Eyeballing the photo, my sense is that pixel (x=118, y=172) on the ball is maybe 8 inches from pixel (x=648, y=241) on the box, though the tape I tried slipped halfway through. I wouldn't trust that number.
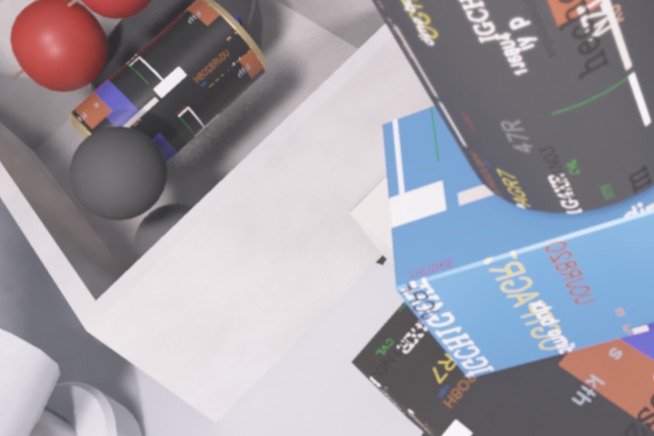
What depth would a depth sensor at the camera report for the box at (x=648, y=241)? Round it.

The box at (x=648, y=241) has a depth from the camera of 10 inches.

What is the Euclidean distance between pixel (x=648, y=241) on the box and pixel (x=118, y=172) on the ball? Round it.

Taking depth into account, pixel (x=648, y=241) on the box and pixel (x=118, y=172) on the ball are 14 inches apart.

